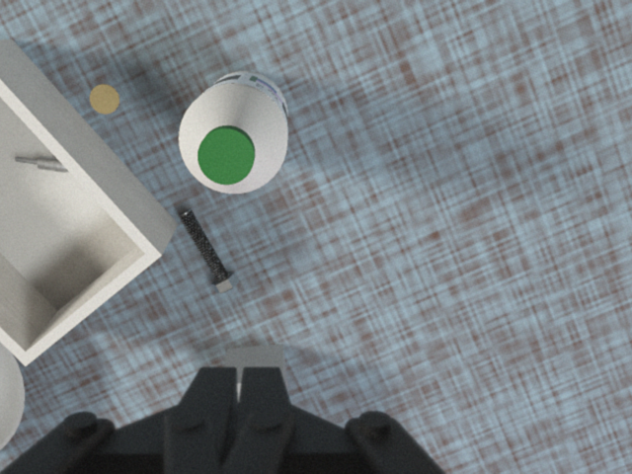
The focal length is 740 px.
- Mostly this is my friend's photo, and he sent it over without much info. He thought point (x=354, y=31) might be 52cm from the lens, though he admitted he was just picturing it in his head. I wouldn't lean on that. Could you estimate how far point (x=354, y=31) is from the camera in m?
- 0.543 m
